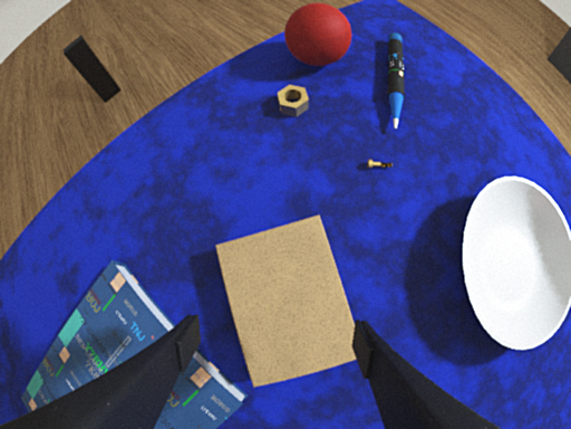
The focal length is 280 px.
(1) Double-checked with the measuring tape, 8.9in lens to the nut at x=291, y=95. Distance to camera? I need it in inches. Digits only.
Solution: 8.9
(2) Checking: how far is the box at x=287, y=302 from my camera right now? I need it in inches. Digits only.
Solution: 6.3
